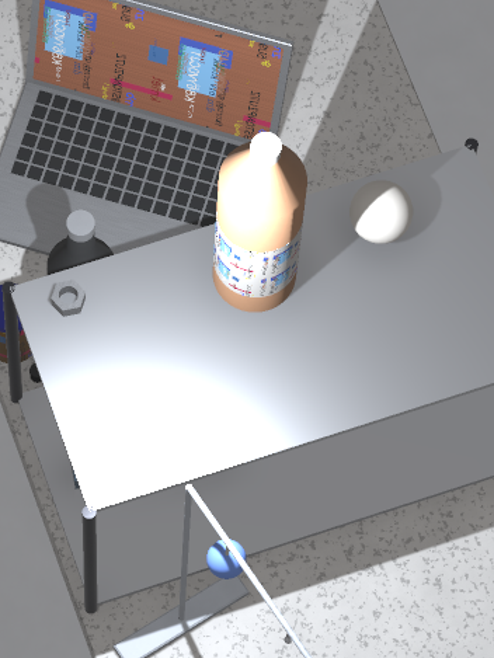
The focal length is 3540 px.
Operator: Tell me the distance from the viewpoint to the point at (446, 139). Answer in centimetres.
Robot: approximately 504cm
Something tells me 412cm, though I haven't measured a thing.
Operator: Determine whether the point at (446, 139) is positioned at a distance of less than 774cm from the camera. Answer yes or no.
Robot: yes
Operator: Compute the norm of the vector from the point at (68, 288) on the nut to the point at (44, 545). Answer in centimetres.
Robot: approximately 114cm
